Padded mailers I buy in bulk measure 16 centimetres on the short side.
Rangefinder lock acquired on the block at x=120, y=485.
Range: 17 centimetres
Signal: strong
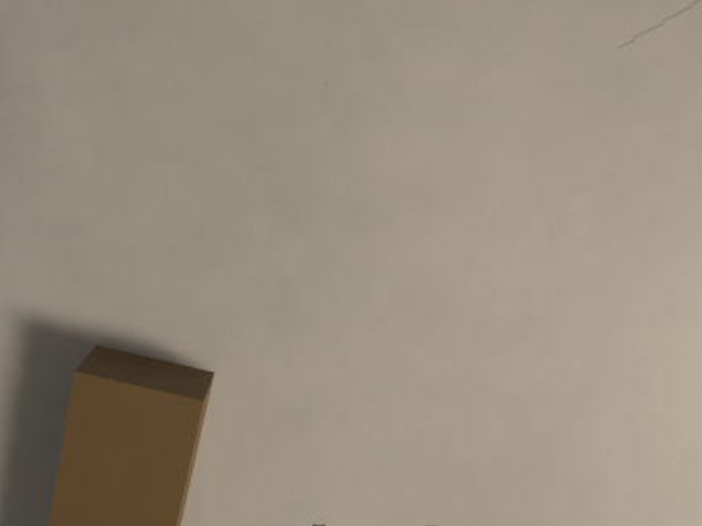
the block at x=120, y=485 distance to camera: 17 centimetres
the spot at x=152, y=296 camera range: 17 centimetres
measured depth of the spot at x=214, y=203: 17 centimetres
